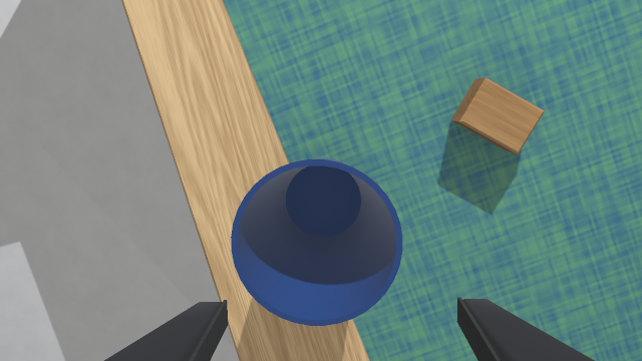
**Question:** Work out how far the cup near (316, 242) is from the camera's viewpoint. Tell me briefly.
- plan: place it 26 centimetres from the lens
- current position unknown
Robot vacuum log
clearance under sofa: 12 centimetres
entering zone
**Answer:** I'd say 35 centimetres.

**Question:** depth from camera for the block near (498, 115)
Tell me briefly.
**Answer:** 32 centimetres, roughly.

